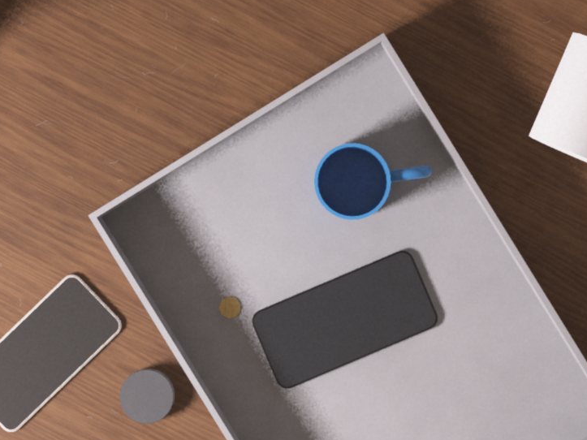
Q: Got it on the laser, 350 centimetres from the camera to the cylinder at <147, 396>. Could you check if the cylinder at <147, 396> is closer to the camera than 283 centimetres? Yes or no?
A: no
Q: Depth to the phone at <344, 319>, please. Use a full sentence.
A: The distance from the camera to the phone at <344, 319> is 351 centimetres.
